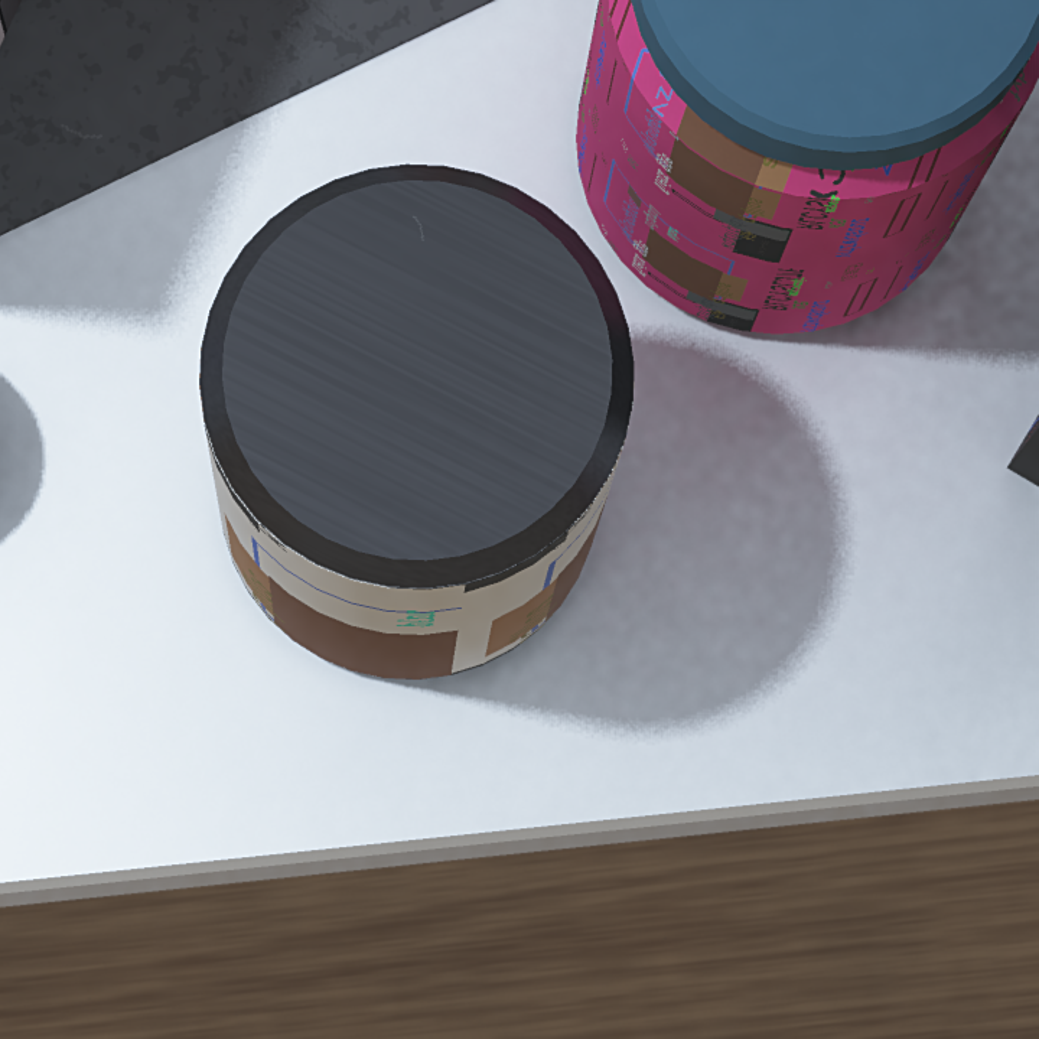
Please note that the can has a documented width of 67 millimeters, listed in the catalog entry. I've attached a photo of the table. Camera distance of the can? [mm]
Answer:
The camera is 613 millimeters from the can.
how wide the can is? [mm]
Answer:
From what you told me, 67 millimeters.
